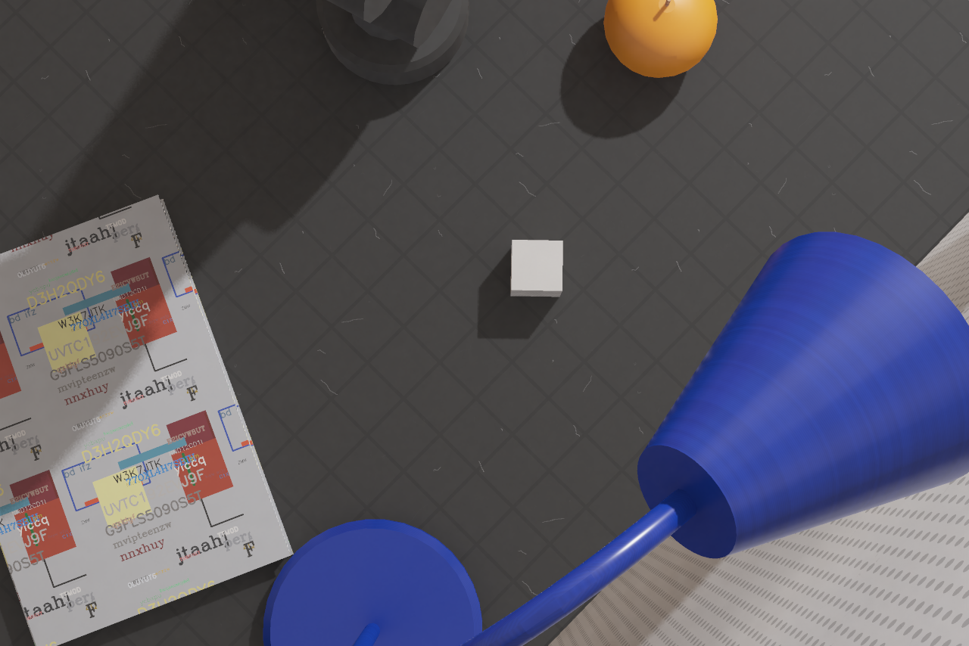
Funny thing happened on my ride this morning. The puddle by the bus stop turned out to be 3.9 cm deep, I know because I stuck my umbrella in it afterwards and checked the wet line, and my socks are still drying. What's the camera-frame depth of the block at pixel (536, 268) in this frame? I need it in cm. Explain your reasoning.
Physical span ~ 3.0 cm
Opposite edges: (511, 267), (562, 268)
Span in pixels = sqrt((562 - 511)**2 + (268 - 267)**2) = 51 px
Focal length ~ 1440 px
Distance = focal length * physical span / span in pixels = 1440 * 3.0 / 51 = 84.7 cm
